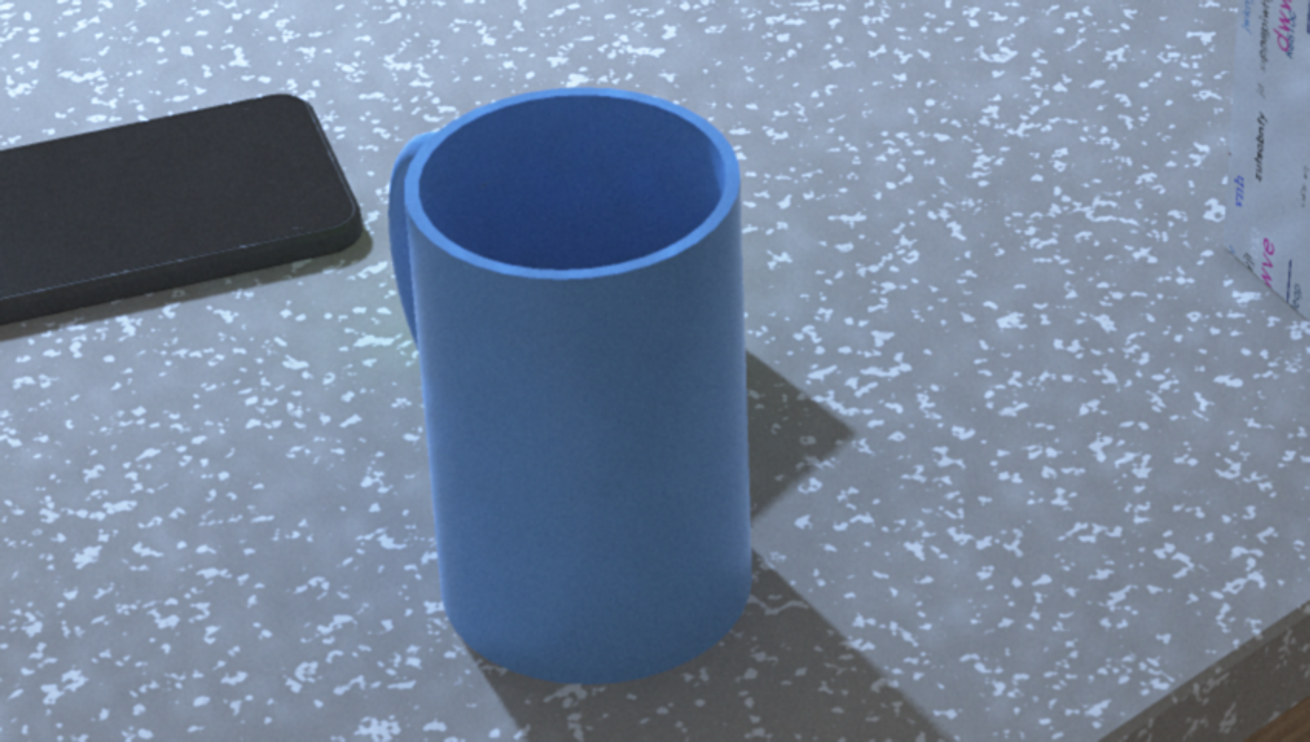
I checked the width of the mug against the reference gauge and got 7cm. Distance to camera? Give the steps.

Real size = 7.0 cm (as stated)
Endpoints: (422, 390), (745, 381)
Apparent size = sqrt((745 - 422)^2 + (390 - 381)^2) = 323 px
Focal length: about 3930 px
Distance = focal length * real size / apparent size = 3930 * 7.0 / 323 = 85.2 cm
